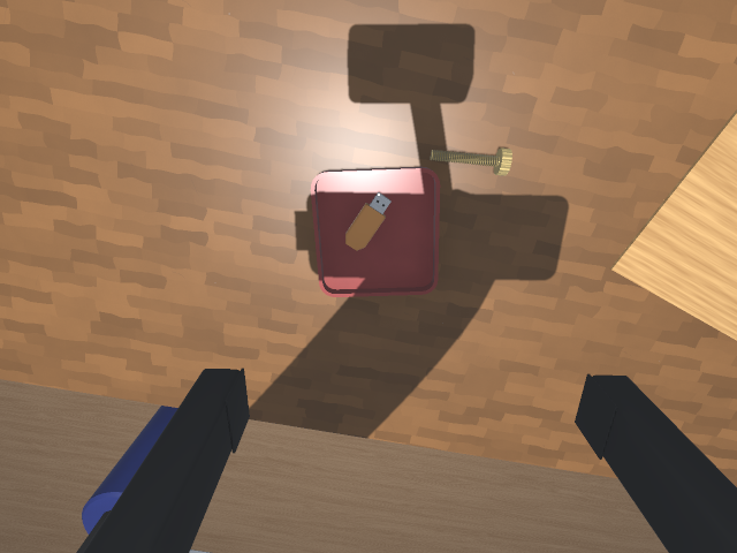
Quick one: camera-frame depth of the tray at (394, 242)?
The tray at (394, 242) sits about 12.7in away.
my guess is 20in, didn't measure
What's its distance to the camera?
Somewhere near 12.7in.
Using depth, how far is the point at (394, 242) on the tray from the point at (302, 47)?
Around 6.1in.
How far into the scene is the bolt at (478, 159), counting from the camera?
Roughly 11.4in.
